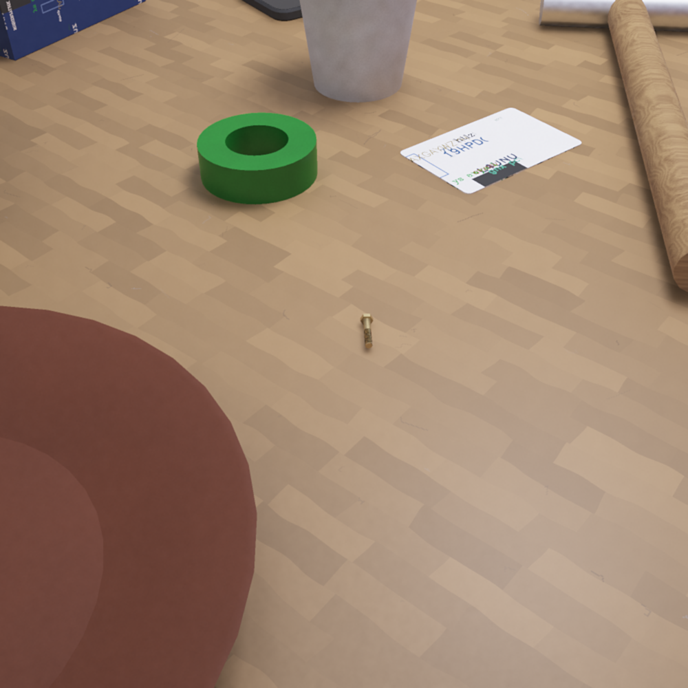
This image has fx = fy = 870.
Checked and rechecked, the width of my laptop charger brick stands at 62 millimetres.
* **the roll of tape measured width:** 58 millimetres
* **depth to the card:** 464 millimetres
